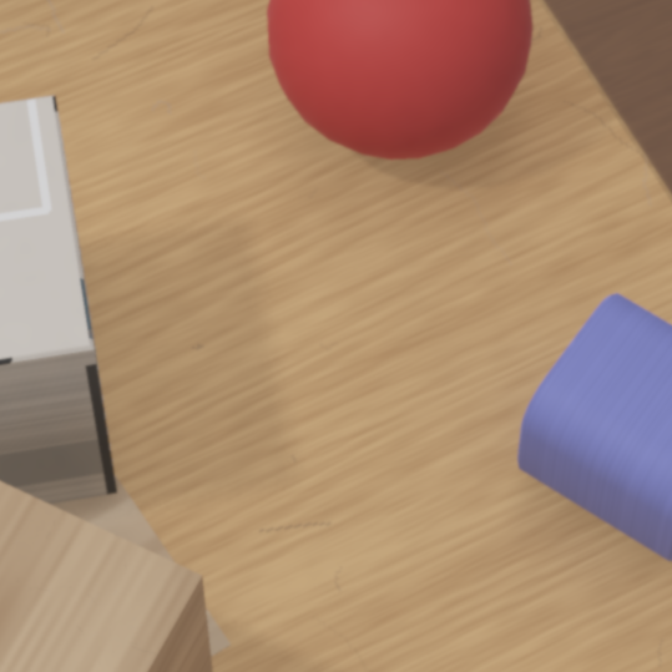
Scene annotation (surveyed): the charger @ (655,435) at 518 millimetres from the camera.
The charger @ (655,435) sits 518 millimetres from the camera.
